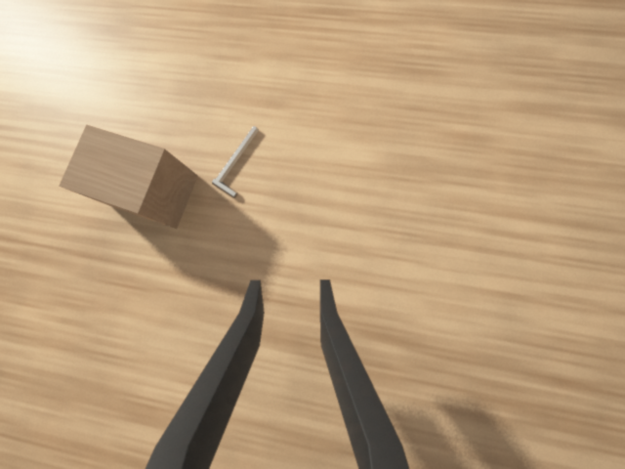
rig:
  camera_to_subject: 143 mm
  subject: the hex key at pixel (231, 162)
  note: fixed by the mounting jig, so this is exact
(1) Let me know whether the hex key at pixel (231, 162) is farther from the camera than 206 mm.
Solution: No
